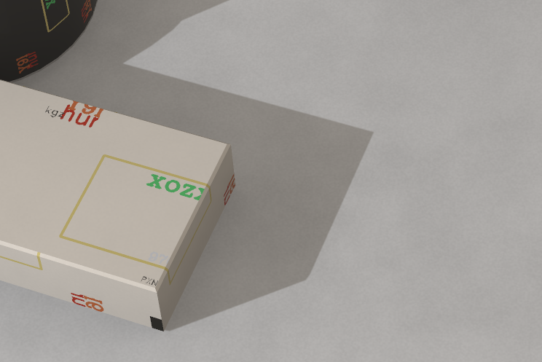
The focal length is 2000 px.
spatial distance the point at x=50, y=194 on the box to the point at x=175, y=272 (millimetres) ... 41
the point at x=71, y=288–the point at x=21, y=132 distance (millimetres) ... 49
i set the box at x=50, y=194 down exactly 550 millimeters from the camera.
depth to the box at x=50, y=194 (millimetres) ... 550
